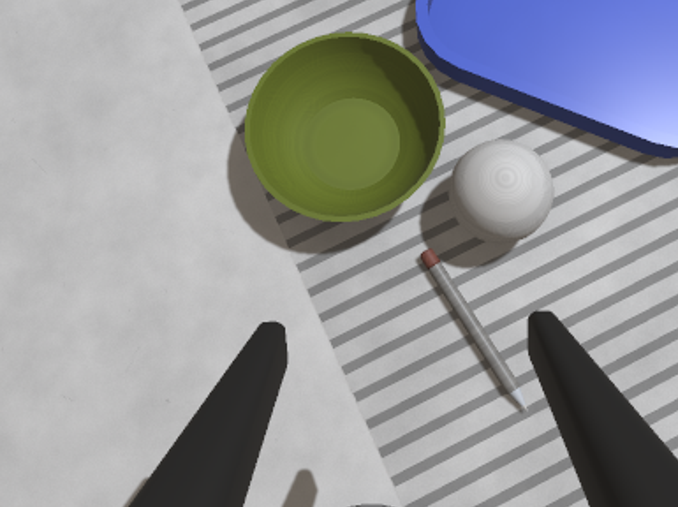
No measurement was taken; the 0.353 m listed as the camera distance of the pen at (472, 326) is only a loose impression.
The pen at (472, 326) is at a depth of 0.348 m.
